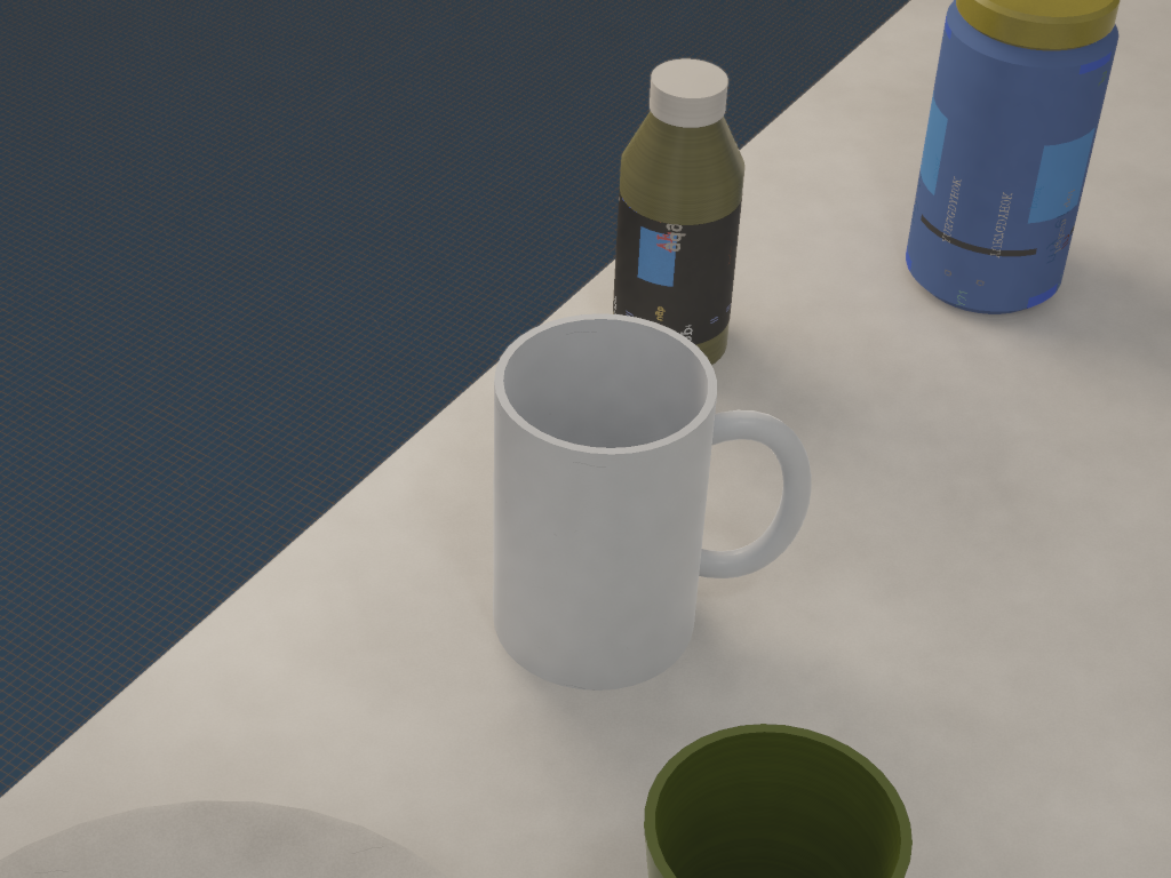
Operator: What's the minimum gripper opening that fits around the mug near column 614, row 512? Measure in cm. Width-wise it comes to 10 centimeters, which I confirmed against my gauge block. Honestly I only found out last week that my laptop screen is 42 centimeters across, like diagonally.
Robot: 10
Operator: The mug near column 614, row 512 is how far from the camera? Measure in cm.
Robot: 58
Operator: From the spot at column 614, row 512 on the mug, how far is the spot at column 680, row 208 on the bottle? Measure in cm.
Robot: 16
